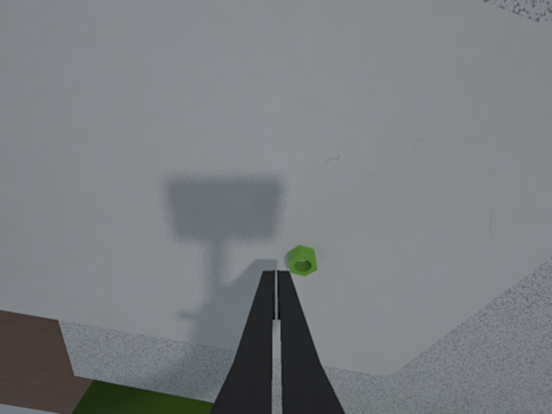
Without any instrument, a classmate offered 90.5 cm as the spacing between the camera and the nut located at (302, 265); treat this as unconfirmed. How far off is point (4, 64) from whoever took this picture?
9.6 cm
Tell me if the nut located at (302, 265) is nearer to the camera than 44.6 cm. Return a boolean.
true
